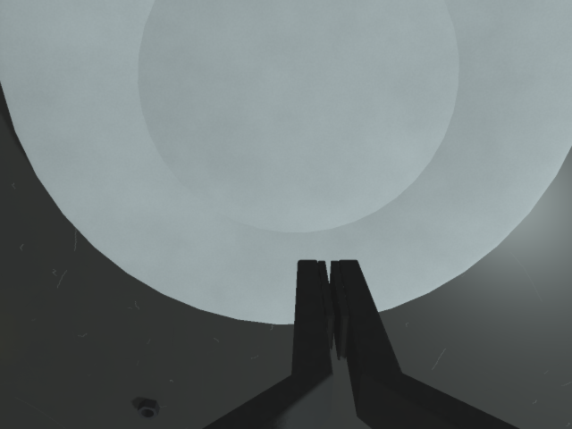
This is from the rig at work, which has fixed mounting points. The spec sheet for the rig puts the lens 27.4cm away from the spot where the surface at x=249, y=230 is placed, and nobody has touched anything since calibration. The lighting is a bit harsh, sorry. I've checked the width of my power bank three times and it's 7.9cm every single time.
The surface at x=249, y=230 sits 27.4cm from the camera.
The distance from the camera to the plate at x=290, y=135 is 24.6cm.
